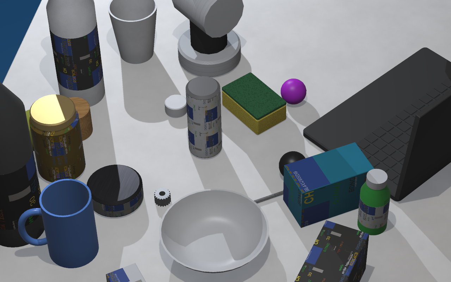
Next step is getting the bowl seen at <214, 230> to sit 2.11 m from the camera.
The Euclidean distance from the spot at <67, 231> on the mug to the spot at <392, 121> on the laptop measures 0.57 m.
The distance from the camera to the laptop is 1.91 m.
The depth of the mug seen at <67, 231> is 1.66 m.
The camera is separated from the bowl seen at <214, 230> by 1.76 m.
